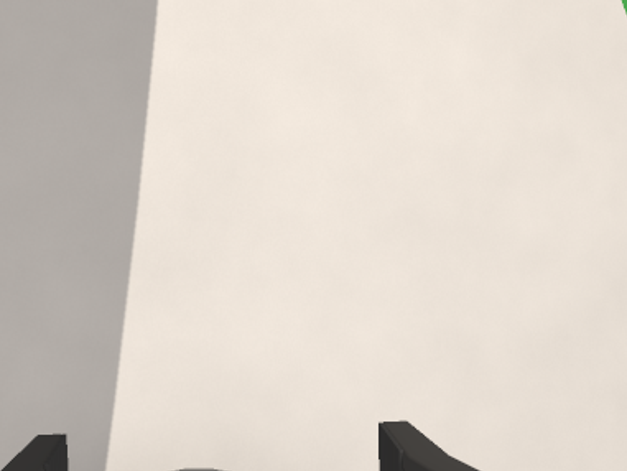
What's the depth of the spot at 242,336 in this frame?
23.9cm.
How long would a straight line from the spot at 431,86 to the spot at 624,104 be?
8.9cm.
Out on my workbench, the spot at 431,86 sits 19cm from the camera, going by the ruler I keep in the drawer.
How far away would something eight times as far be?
152cm.
